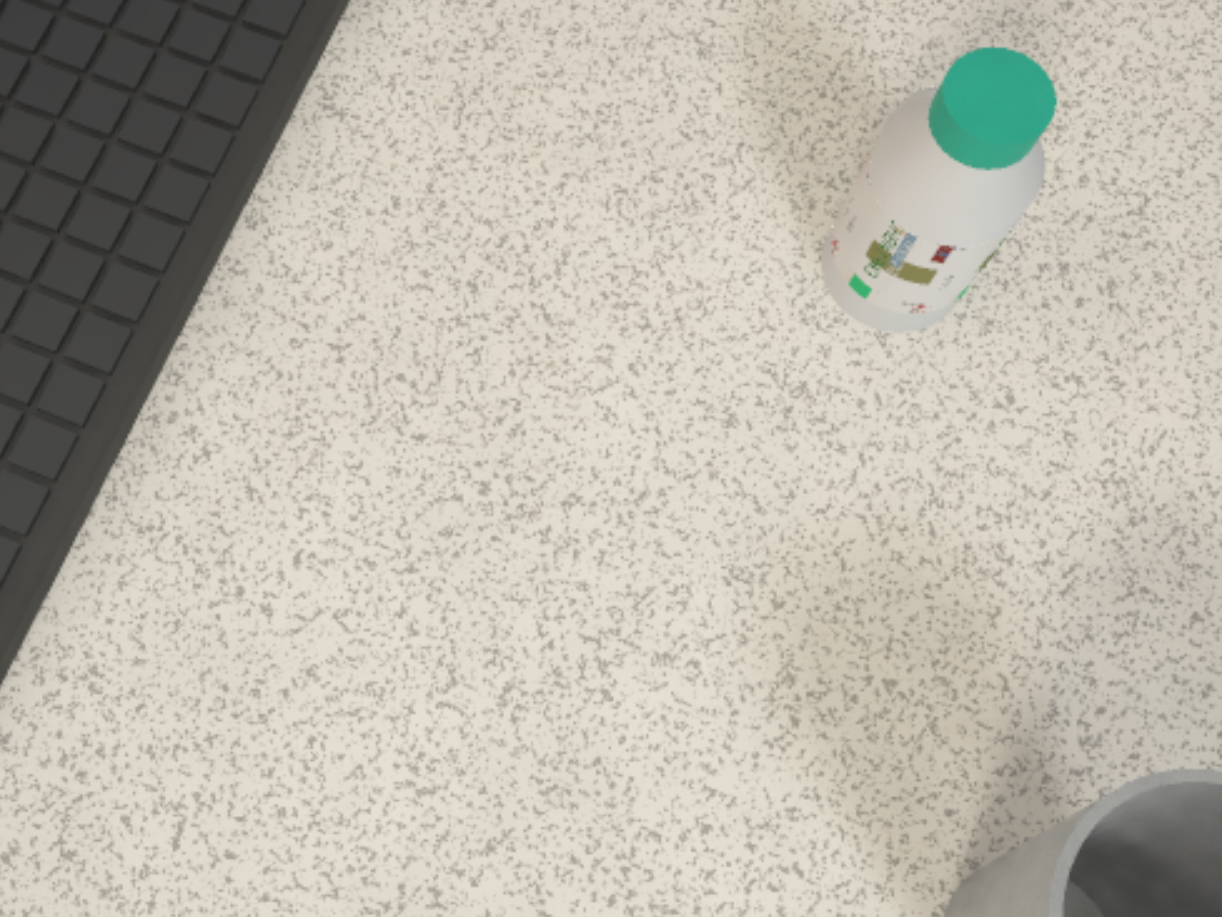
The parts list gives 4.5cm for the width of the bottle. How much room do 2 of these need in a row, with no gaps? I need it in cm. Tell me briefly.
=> Going by the figure you gave, it's 9cm.
